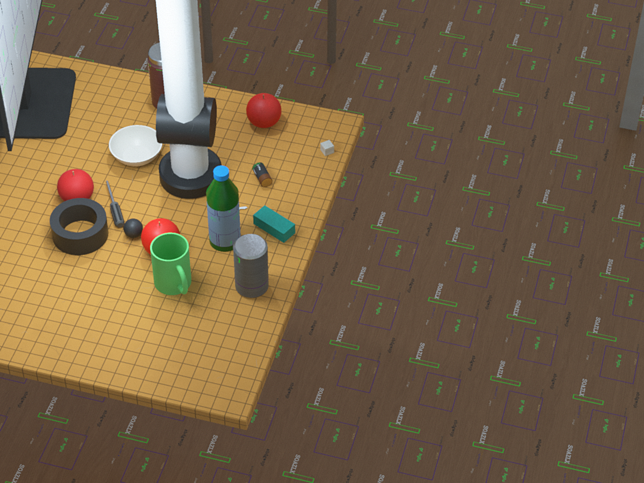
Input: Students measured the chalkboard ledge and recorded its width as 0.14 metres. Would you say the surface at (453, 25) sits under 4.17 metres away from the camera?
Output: No
